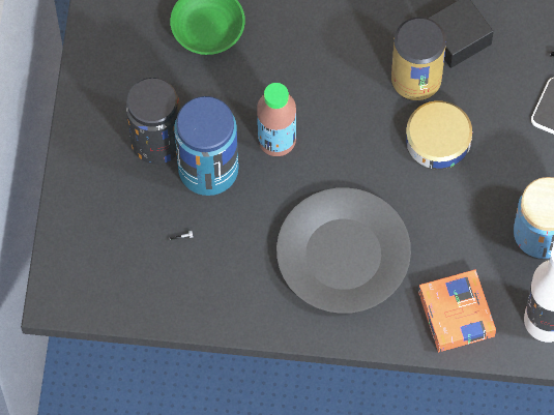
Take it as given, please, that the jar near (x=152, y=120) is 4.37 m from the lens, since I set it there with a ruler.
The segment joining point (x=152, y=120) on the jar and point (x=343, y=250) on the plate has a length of 0.38 m.
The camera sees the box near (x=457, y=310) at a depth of 4.39 m.
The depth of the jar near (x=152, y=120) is 4.37 m.
